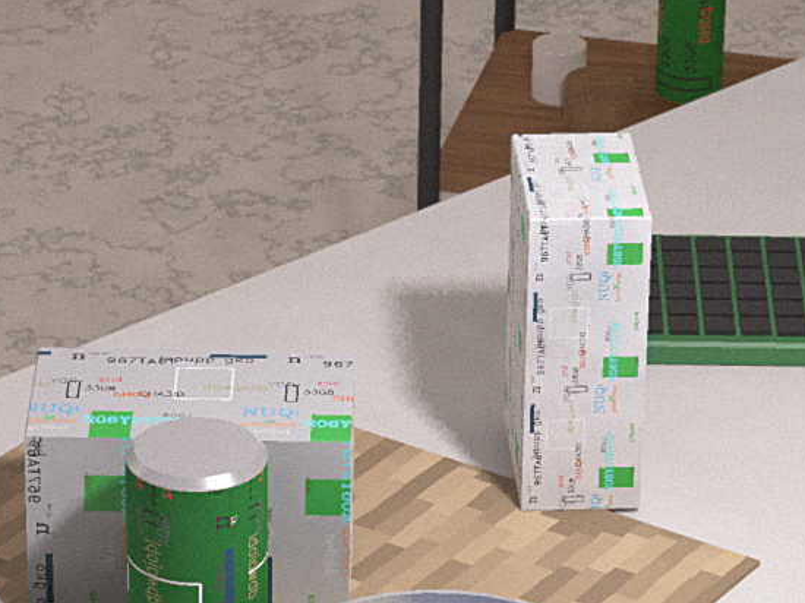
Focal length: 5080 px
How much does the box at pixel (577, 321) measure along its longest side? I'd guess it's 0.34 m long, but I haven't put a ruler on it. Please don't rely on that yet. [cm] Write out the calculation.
Distance from the camera ≈ 253.7 cm
Endpoints: (572, 508), (582, 133)
Span in the image = √((582 − 572)² + (508 − 133)²) = 375 px
True span = distance from the camera × span in the image / focal length = 253.7 × 375 / 5080 = 18.7 cm
